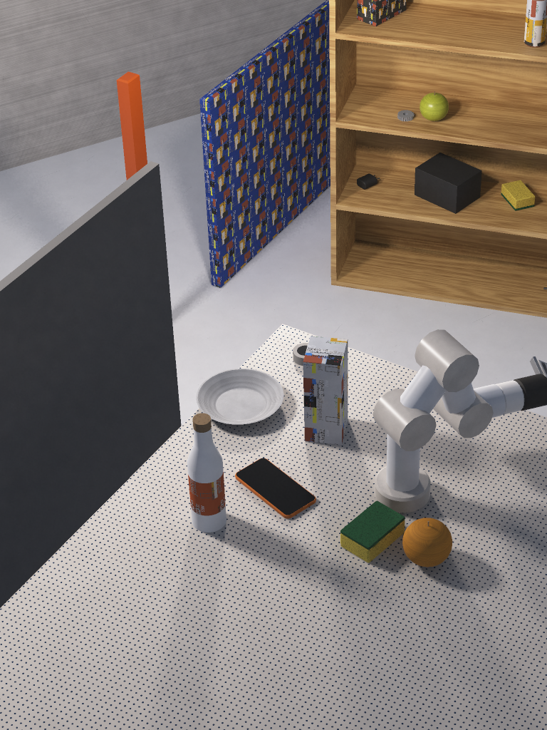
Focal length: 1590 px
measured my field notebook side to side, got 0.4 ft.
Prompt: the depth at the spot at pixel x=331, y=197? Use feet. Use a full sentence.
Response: Relative to the camera, the spot at pixel x=331, y=197 sits at a depth of 14.6 ft.

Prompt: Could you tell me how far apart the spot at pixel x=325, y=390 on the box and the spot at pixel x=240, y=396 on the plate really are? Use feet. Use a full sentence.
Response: The 3D distance between the spot at pixel x=325, y=390 on the box and the spot at pixel x=240, y=396 on the plate comes to 0.8 ft.

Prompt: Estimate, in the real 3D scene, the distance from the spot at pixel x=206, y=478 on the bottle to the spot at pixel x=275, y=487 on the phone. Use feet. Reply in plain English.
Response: Straight-line distance, the spot at pixel x=206, y=478 on the bottle to the spot at pixel x=275, y=487 on the phone: 0.6 ft.

